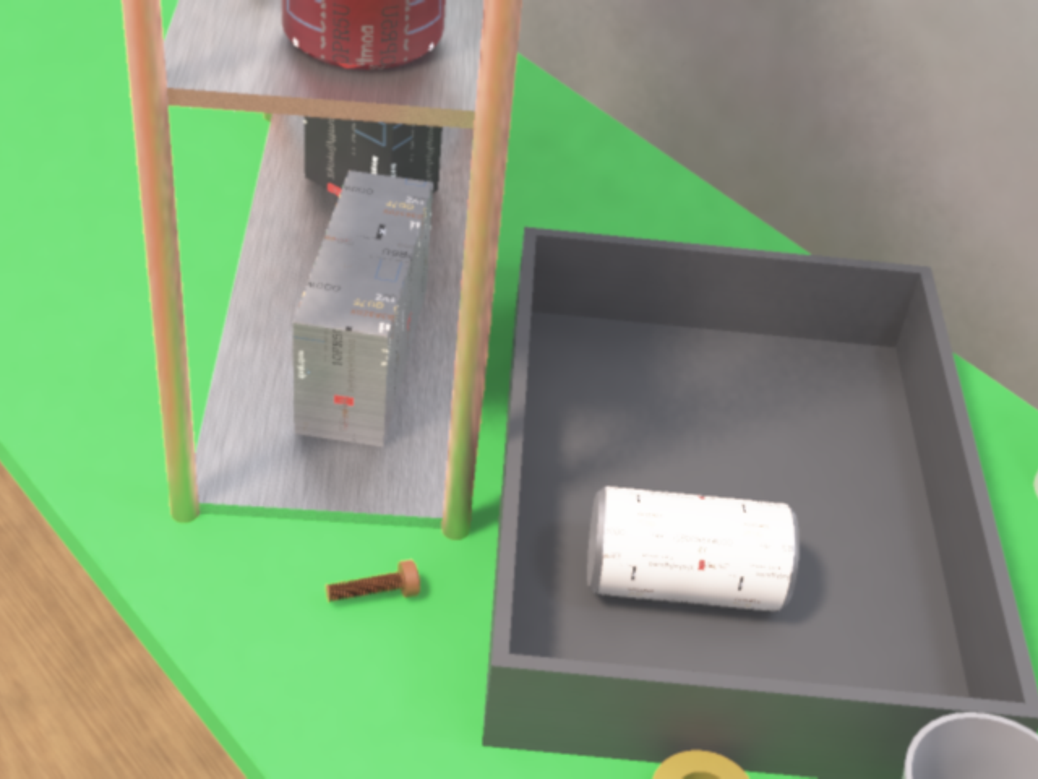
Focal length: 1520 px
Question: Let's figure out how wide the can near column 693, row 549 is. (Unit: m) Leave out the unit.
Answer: 0.063

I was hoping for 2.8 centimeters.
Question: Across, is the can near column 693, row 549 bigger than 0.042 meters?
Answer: Yes

